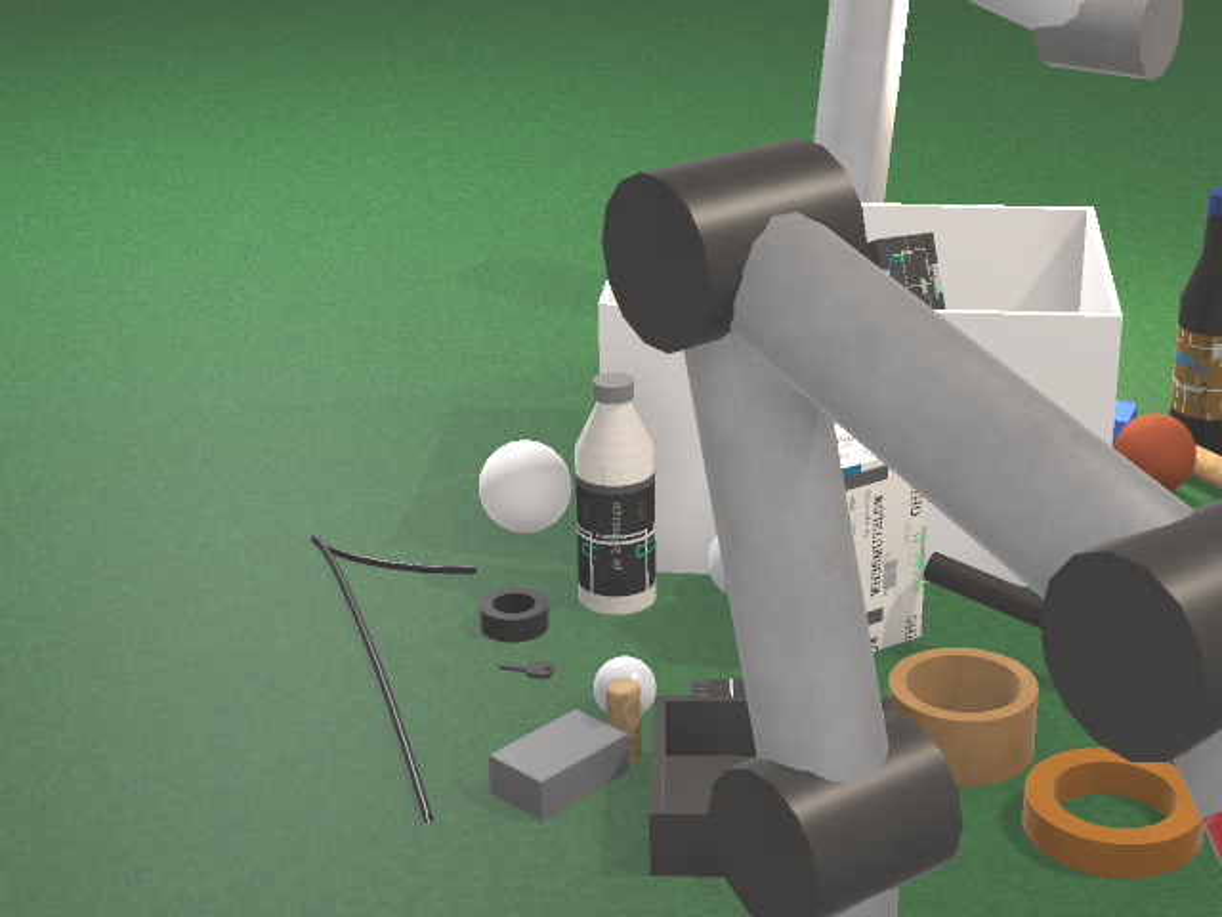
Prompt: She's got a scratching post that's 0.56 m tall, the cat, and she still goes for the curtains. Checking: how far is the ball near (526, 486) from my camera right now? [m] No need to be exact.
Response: 1.7

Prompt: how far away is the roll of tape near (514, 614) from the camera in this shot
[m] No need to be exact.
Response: 1.6

